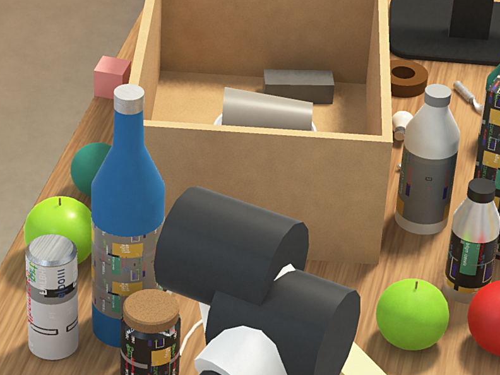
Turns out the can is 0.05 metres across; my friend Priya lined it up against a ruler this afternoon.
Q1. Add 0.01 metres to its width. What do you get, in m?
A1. 0.06 metres

